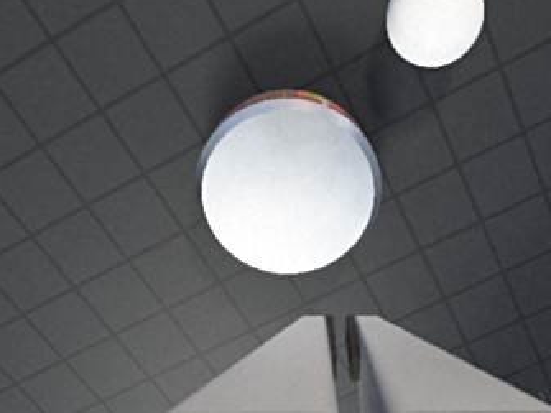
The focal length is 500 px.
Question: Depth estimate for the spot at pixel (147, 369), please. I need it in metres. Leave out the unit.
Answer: 0.303

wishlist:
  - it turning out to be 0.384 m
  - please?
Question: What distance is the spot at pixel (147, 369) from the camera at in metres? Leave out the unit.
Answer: 0.303

